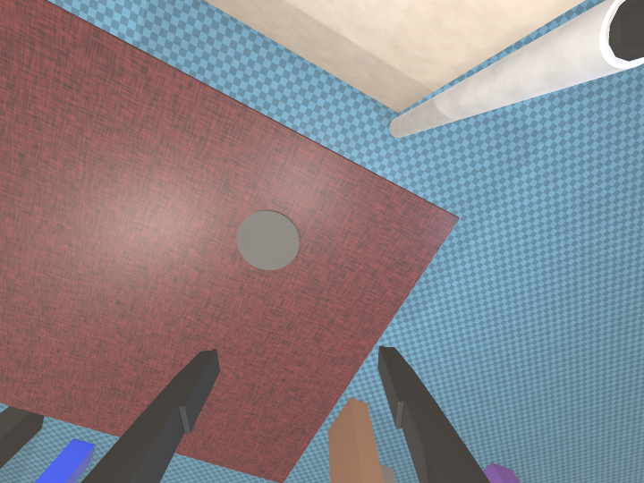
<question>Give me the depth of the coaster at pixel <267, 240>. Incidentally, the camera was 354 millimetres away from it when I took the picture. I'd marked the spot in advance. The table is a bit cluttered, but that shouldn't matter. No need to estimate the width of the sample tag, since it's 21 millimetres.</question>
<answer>354 millimetres</answer>
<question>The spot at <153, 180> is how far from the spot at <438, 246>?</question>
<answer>410 millimetres</answer>
